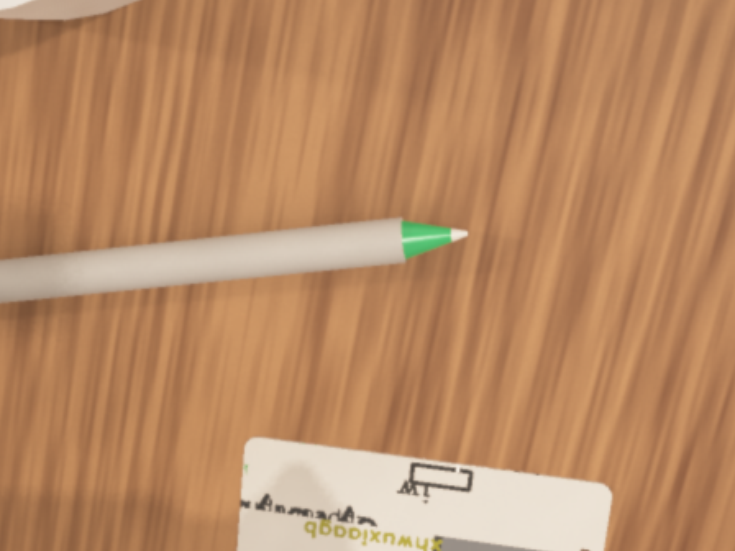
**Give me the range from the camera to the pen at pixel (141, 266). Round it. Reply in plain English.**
The camera is separated from the pen at pixel (141, 266) by 24 cm.

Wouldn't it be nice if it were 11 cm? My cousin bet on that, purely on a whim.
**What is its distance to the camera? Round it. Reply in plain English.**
The range from the camera to the pen at pixel (141, 266) is 24 cm.

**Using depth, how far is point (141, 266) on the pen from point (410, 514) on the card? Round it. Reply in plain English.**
From point (141, 266) on the pen to point (410, 514) on the card it is 9 cm.

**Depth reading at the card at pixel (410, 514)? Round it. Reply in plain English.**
The card at pixel (410, 514) has a depth from the camera of 25 cm.

